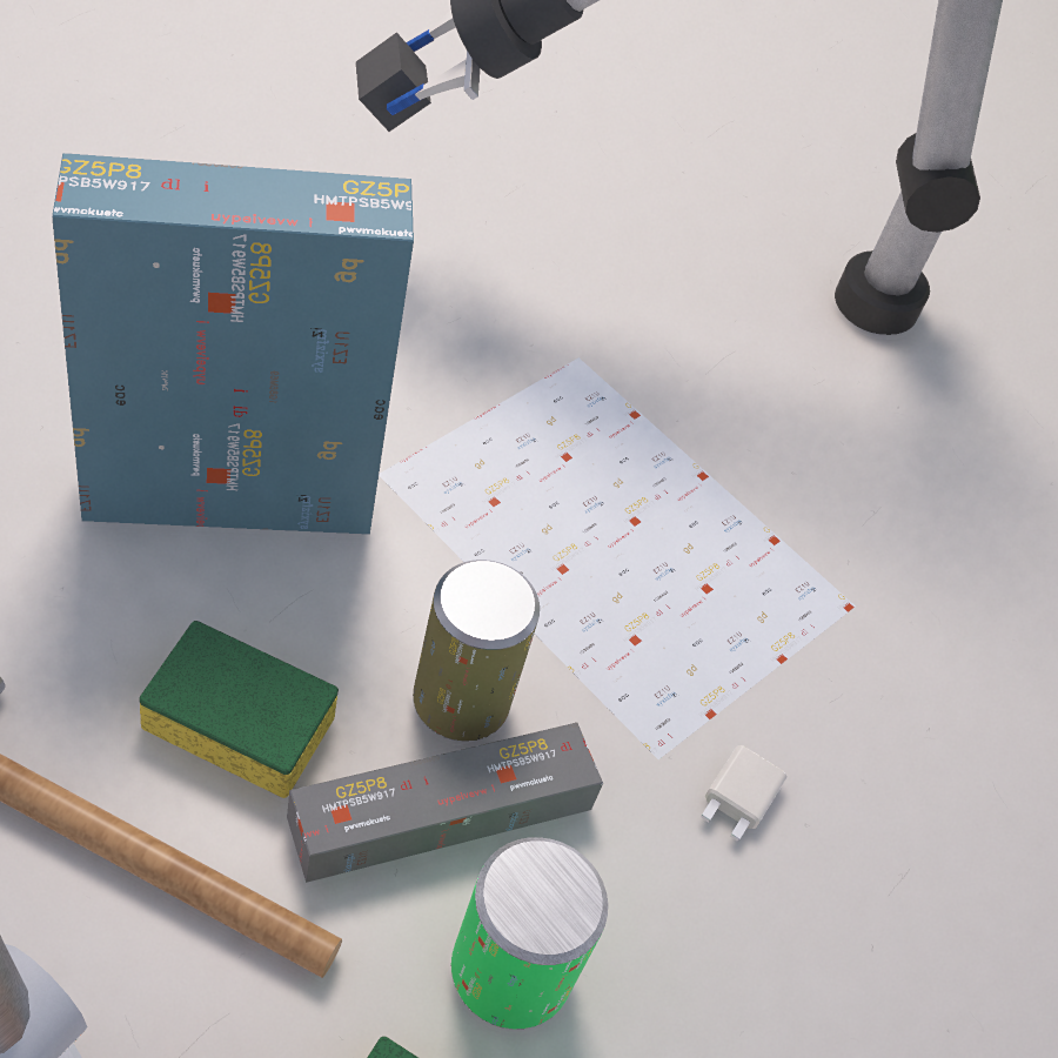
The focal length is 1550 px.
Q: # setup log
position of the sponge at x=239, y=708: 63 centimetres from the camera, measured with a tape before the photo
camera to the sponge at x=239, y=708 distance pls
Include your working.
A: Distance ~ 63.0 cm (your figure)
No estimate is needed, so the answer is 63.0 cm.
